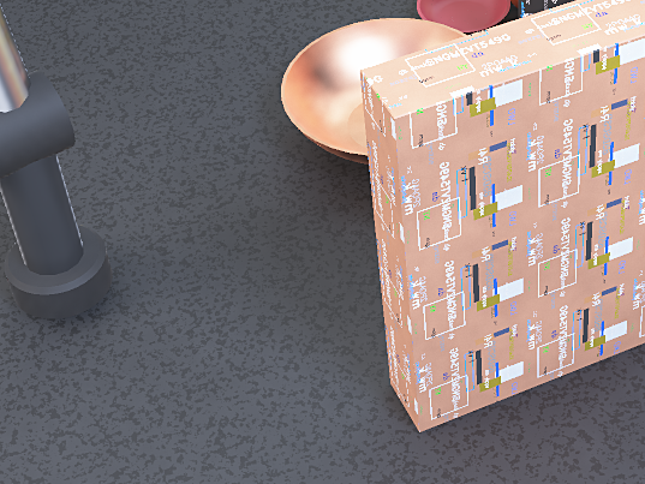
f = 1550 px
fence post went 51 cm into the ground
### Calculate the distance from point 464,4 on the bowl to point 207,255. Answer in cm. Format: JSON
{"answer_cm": 37.8}

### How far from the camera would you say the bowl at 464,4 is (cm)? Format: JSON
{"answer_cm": 144.2}

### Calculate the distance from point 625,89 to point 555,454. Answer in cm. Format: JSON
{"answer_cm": 27.1}

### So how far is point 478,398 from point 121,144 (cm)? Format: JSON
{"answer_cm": 42.5}

